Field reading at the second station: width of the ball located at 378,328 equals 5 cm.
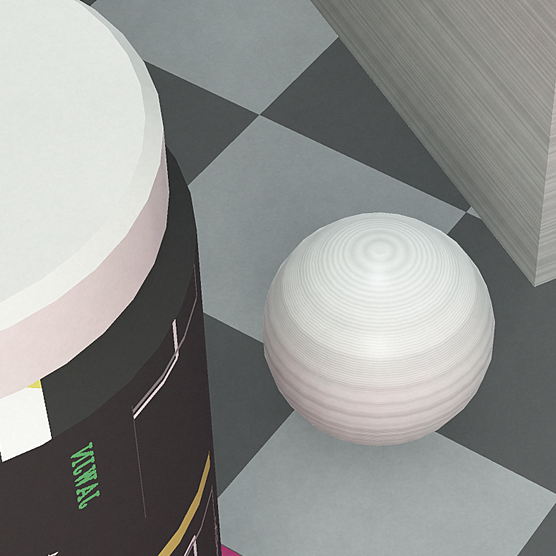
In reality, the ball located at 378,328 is 5 cm wide.
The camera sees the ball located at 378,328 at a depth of 42.9 cm.
